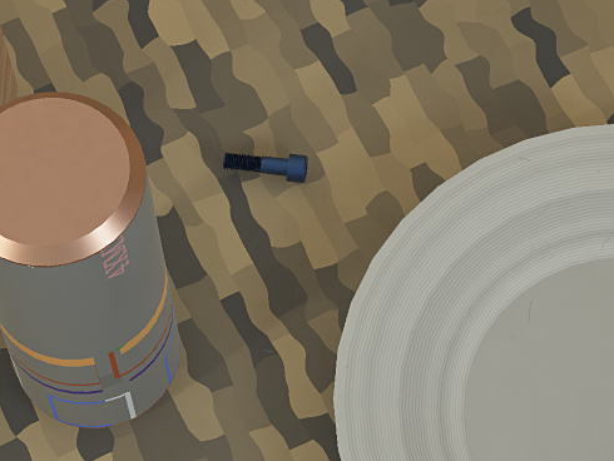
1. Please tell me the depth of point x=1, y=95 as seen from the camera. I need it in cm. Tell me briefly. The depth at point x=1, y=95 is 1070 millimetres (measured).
The depth at point x=1, y=95 is 107 centimeters.
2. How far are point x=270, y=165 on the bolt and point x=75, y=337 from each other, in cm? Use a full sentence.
A straight line from point x=270, y=165 on the bolt to point x=75, y=337 would be 17.4 centimeters long.
